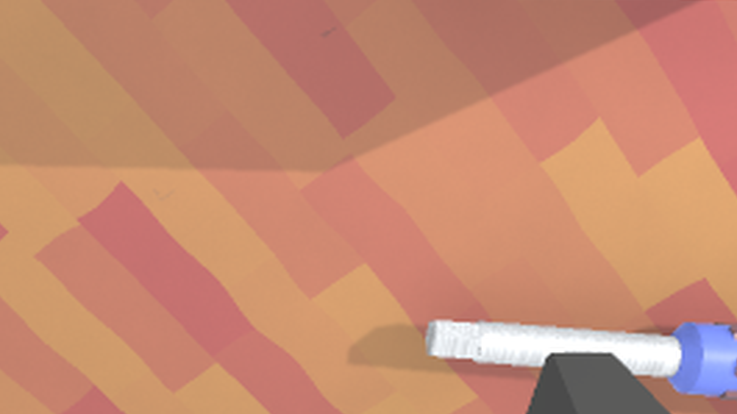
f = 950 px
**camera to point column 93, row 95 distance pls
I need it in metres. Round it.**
approx. 0.19 m

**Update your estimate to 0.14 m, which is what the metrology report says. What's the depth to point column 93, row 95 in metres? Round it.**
0.14 m

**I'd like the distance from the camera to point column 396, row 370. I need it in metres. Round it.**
approx. 0.16 m

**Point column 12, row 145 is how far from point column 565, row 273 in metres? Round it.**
approx. 0.09 m

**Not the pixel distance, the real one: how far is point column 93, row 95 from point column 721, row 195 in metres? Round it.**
approx. 0.1 m

